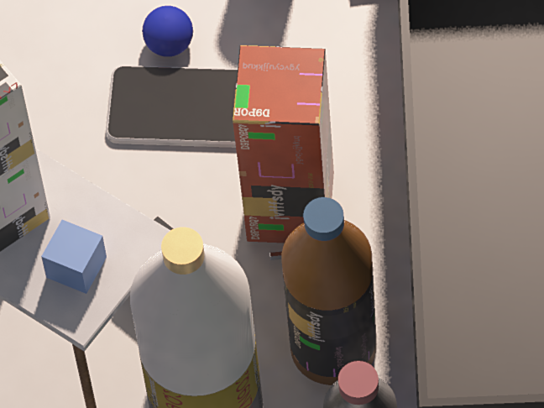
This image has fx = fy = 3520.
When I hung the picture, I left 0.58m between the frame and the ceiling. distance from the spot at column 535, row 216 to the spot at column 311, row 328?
about 0.25m
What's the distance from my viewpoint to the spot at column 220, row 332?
about 2.56m
